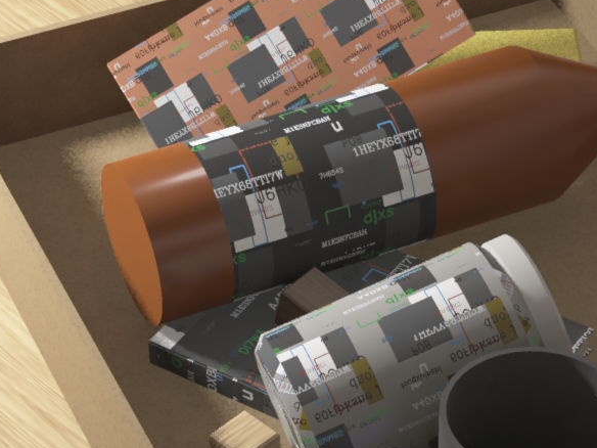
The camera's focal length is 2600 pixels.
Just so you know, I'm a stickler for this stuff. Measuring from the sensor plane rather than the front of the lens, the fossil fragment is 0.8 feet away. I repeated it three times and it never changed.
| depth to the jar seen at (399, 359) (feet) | 4 |
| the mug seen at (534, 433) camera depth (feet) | 4.1 |
